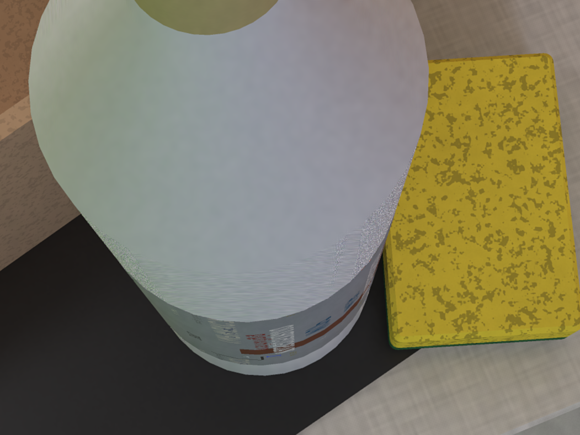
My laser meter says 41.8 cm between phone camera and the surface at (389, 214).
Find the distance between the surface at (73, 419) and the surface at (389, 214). 31.4 cm
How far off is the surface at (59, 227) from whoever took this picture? 69 cm
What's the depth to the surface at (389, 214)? 41.8 cm
